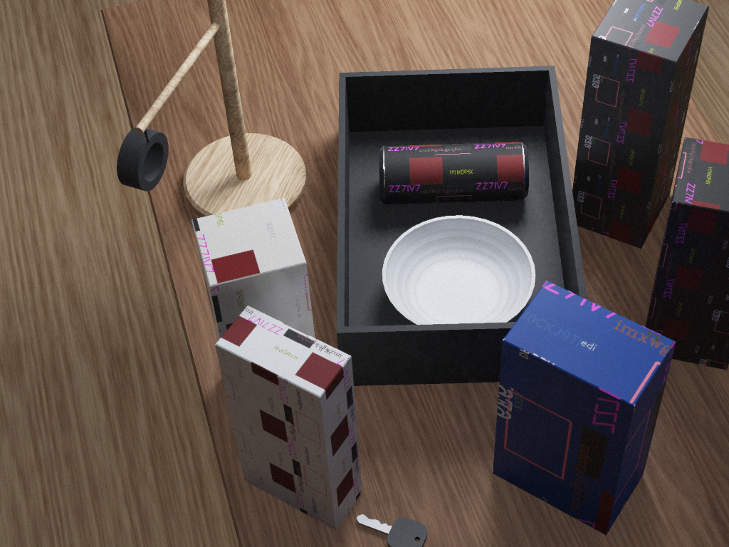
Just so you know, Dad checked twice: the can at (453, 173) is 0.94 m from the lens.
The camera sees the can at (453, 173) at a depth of 0.94 m.
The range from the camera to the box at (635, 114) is 0.85 m.
